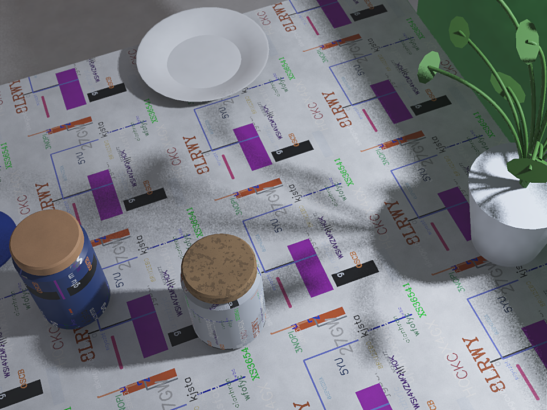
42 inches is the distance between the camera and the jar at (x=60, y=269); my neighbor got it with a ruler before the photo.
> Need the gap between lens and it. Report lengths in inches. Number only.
42
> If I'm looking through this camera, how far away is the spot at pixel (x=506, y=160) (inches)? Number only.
45.7
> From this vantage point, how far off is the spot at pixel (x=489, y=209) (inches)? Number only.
43.8
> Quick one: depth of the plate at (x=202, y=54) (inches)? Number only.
59
